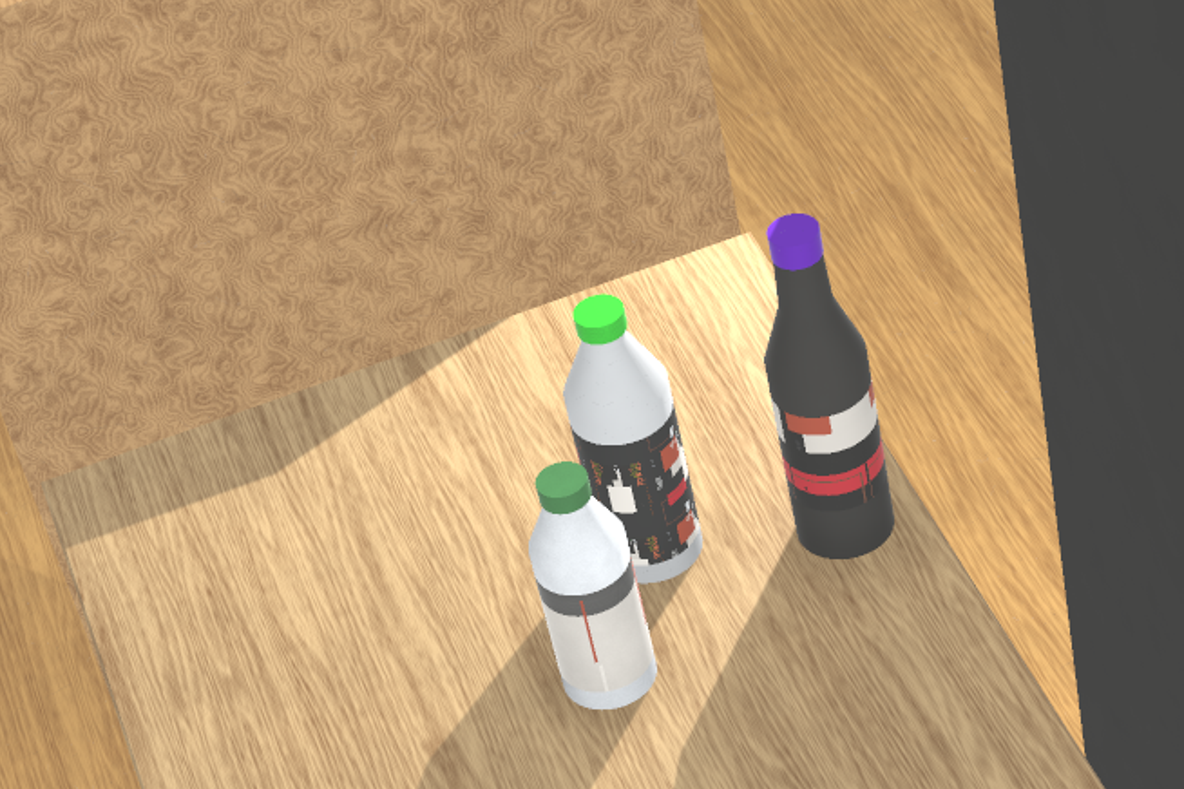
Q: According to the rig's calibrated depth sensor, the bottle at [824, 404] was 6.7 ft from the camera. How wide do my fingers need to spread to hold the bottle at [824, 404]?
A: 0.2 ft wide.
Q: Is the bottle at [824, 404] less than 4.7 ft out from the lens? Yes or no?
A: no
